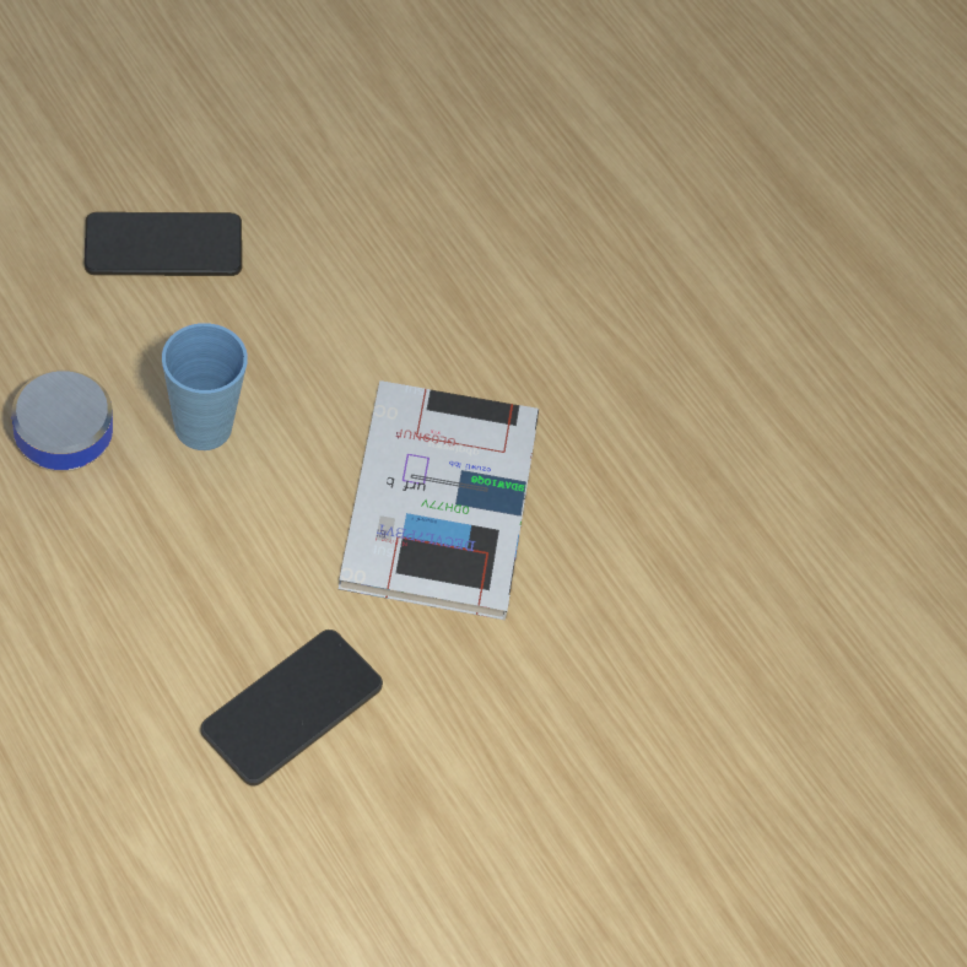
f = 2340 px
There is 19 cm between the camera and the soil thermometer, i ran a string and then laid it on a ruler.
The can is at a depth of 197 cm.
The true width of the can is 8 cm.
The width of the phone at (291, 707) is 7 cm.
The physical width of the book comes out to 14 cm.
